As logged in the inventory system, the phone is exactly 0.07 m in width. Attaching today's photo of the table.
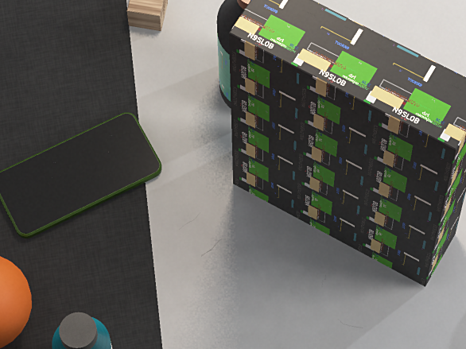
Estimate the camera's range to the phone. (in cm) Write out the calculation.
True size ≈ 7.0 cm (your figure)
Endpoints: (61, 142), (93, 207)
Size in pixels = √((93 - 61)² + (207 - 142)²) = 72 px
Focal length ≈ 1930 px
Depth = focal length · true size / size in pixels = 1930 · 7.0 / 72 = 187.6 cm
